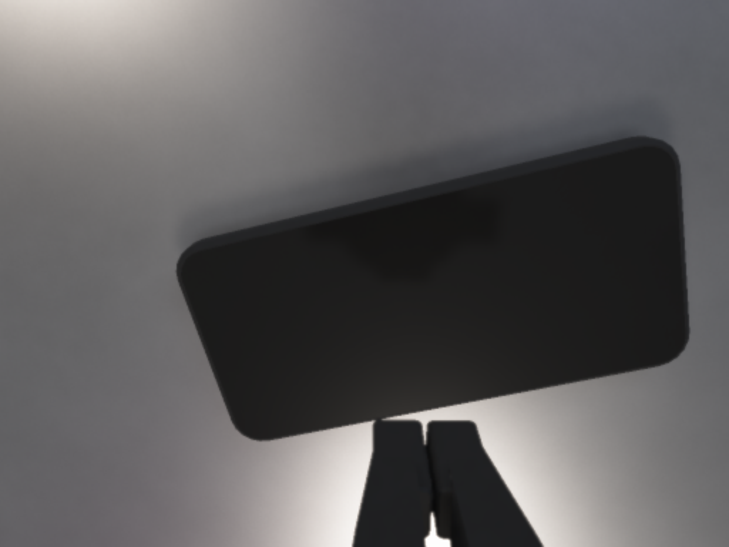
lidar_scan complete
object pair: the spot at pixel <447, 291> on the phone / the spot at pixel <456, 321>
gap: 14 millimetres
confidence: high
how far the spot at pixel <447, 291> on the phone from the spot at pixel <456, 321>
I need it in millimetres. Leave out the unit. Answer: 14
